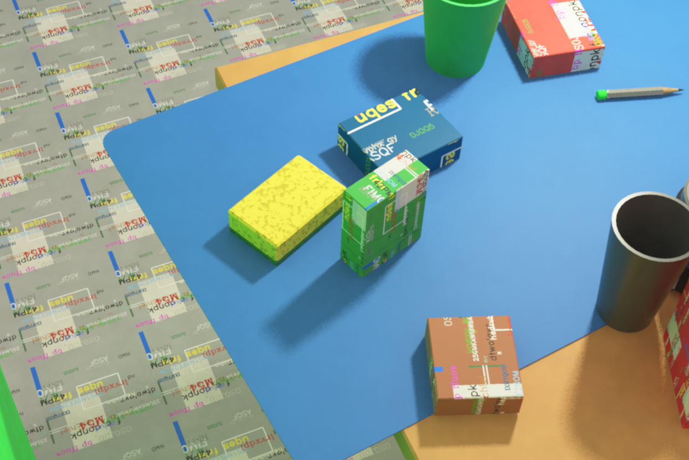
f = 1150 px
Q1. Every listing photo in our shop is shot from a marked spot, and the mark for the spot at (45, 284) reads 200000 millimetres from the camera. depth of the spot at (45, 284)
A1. It looks closer to 1821 millimetres, so I'd double-check that 200000 millimetres.

